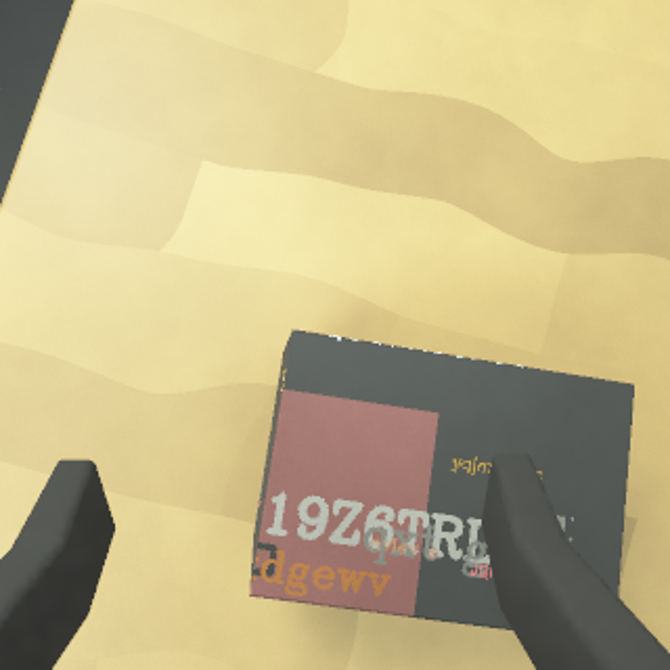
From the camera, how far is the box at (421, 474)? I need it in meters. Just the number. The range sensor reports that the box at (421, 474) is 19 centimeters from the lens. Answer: 0.19
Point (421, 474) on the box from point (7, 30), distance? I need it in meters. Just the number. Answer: 1.035
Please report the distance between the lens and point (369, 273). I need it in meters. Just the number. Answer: 0.285
